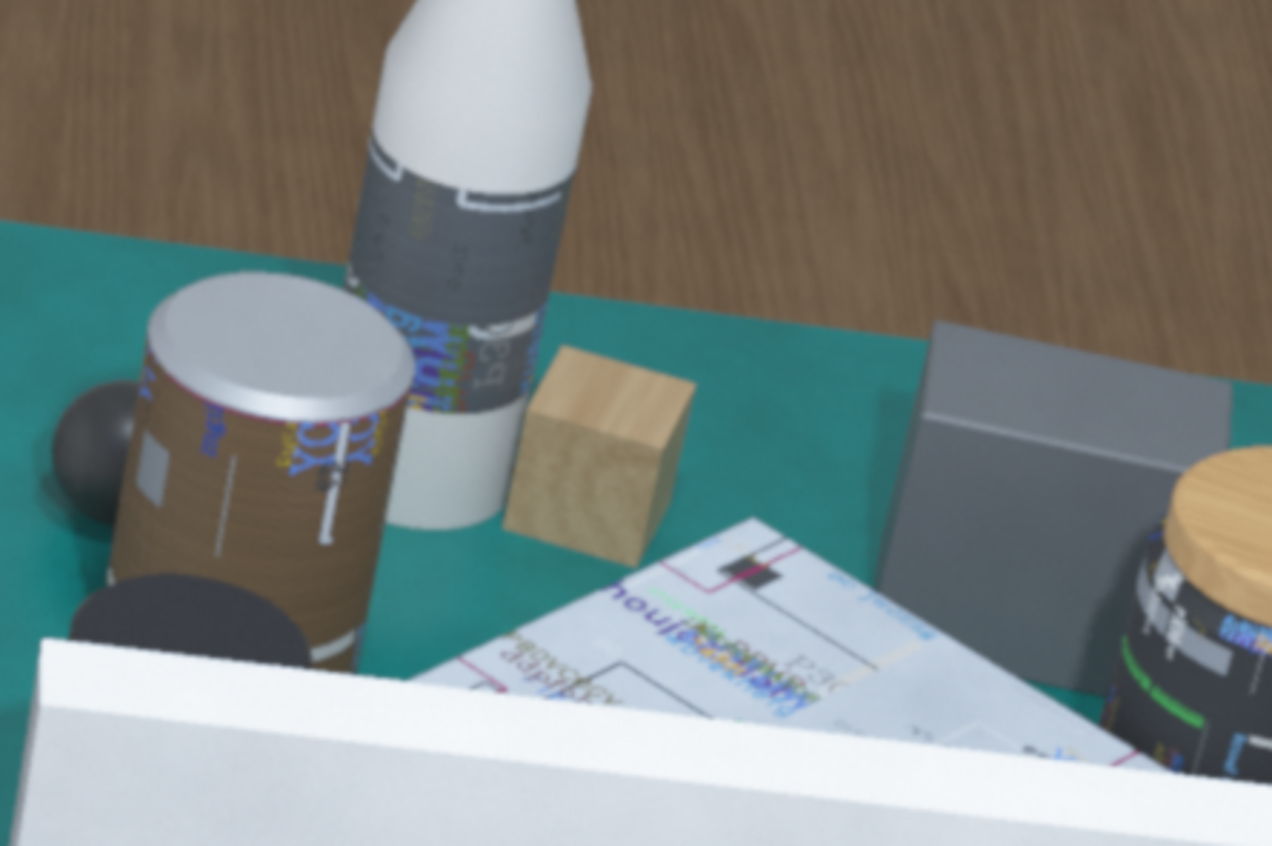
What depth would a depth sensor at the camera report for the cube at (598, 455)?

approximately 1.87 metres

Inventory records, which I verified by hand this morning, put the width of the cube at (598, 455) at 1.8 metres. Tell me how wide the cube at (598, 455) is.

About 0.05 metres, going by the photo. Is 1.8 metres a typo?

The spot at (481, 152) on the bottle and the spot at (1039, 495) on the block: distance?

approximately 0.19 metres

